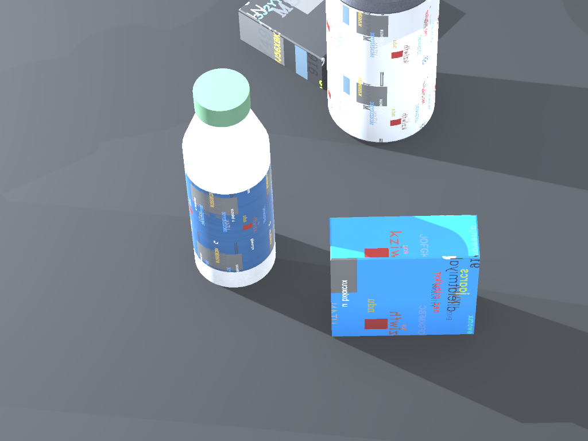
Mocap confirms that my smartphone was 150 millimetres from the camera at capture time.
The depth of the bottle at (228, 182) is 1044 millimetres.
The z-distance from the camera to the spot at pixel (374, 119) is 1161 millimetres.
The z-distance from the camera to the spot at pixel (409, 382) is 1078 millimetres.
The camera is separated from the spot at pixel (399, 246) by 1043 millimetres.
